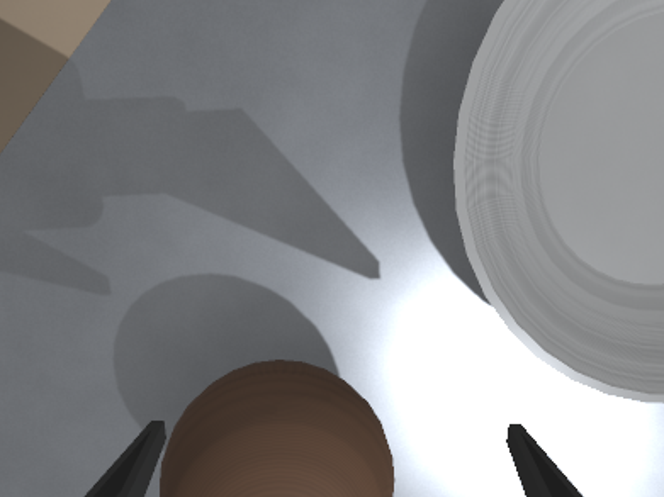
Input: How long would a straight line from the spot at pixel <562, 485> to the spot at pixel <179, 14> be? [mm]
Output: Approx. 160 mm.
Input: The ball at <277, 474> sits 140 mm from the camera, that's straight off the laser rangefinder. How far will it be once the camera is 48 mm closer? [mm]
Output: 92 mm.
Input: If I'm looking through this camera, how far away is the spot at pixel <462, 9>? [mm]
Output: Approx. 184 mm.
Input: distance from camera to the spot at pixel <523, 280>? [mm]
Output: Approx. 184 mm.
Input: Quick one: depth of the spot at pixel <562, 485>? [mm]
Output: Approx. 125 mm.
